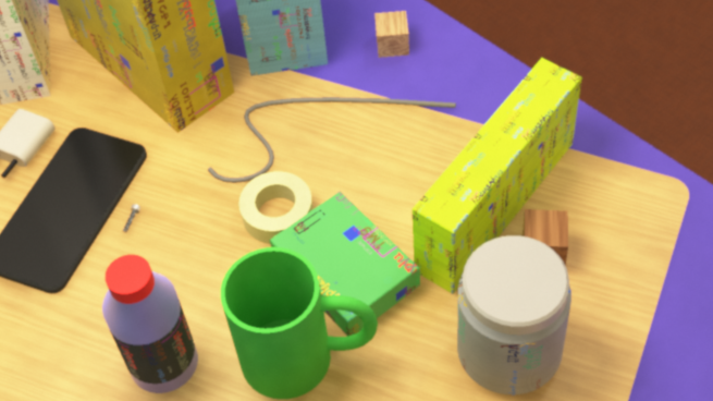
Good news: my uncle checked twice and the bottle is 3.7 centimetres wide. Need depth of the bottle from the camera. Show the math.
Physical span ≈ 3.7 cm (from the question)
Edge pixels: (112, 336), (182, 310)
Apparent span = √((182 − 112)² + (336 − 310)²) = 75 px
Focal length ≈ 1170 px
Depth = focal length × physical span / apparent span = 1170 × 3.7 / 75 = 57.7 cm
